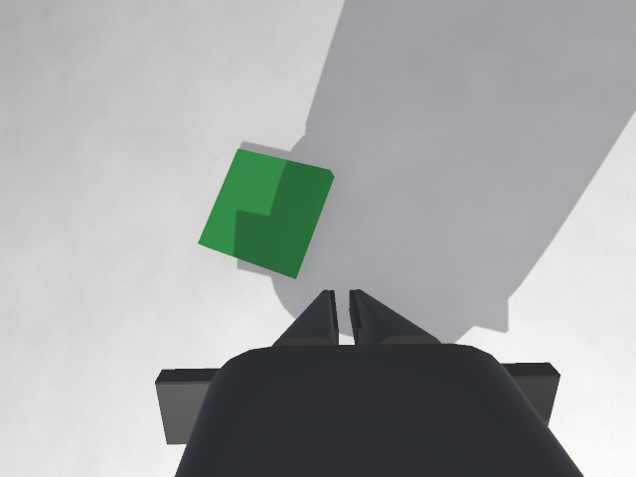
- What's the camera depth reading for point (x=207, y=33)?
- 22.9 cm
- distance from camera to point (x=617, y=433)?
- 12.4 cm
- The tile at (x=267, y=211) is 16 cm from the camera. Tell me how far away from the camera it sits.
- 16 cm
